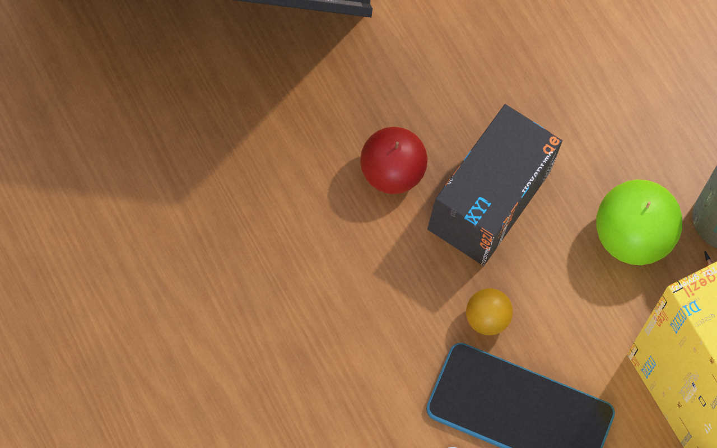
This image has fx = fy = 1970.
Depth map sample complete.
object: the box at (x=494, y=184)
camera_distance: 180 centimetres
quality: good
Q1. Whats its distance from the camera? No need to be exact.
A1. 180 centimetres

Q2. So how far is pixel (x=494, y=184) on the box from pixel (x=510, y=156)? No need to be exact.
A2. ~3 centimetres

